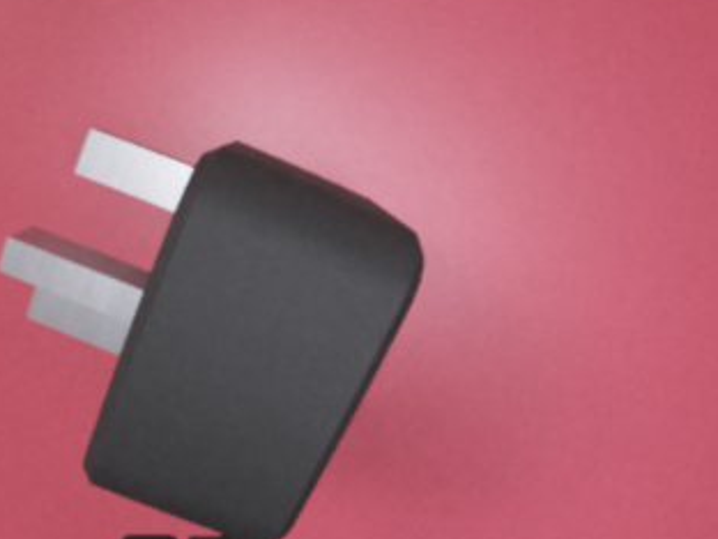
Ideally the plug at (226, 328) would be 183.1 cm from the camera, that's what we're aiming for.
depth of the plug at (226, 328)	5.7 cm.
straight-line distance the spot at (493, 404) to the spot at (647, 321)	3.3 cm.
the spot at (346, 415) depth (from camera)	6.1 cm.
